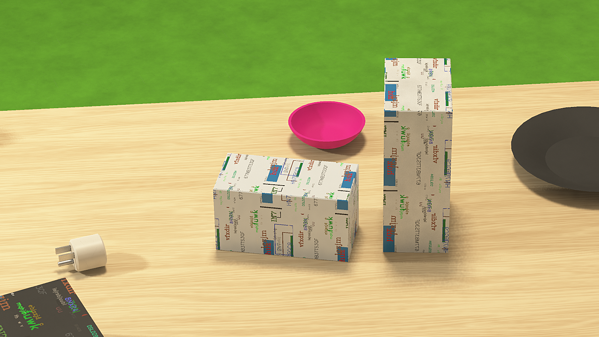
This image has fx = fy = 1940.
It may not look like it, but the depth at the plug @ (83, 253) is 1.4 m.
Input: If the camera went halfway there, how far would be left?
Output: 0.7 m
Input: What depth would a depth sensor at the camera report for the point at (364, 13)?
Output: About 3.08 m
